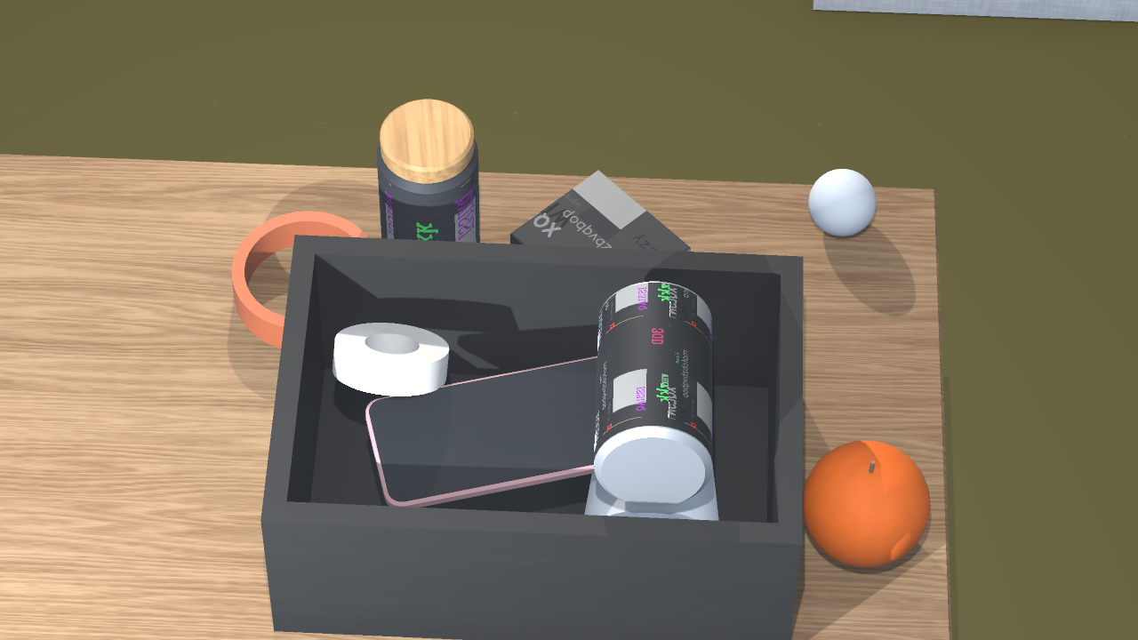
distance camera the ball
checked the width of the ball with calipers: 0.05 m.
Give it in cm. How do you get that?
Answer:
Physical size = 5.0 cm (your figure)
Edges: (809, 202), (876, 202)
Apparent size = 876 - 809 = 67 px
Focal length ≈ 3270 px
Distance = focal length · physical size / apparent size = 3270 · 5.0 / 67 = 244.0 cm
